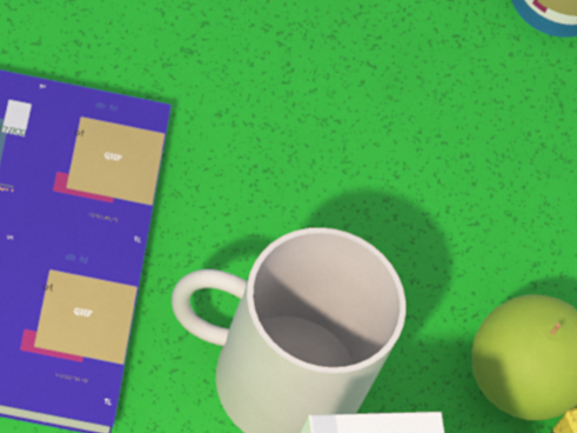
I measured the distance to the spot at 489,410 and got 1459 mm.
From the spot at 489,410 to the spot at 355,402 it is 130 mm.
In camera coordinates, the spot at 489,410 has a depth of 1459 mm.
